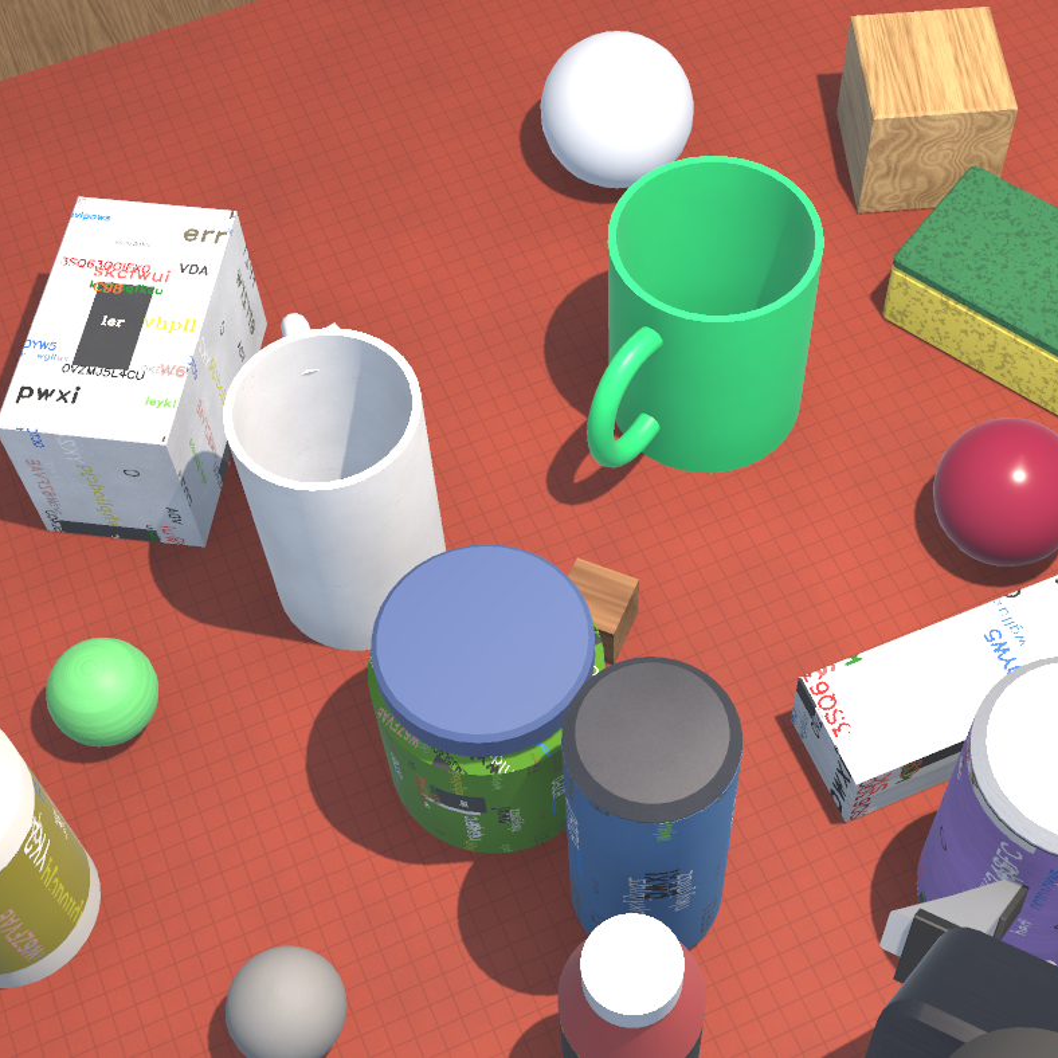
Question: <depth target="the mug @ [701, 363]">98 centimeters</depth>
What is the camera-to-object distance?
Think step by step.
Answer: Distance ≈ 98.0 cm (your figure)
No estimate is needed, so the answer is 98.0 cm.
